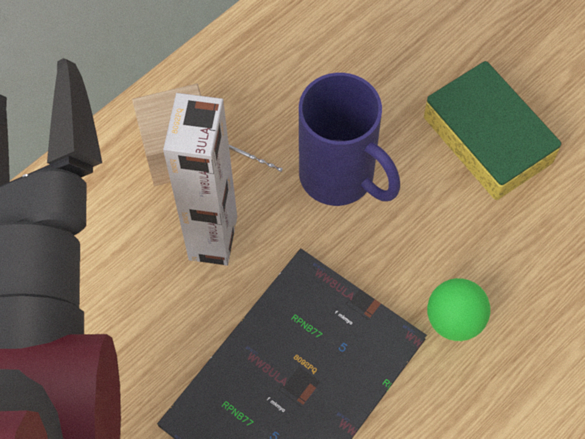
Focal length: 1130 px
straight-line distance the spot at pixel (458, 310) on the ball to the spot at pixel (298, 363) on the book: 0.141 m
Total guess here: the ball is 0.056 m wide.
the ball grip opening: 0.051 m
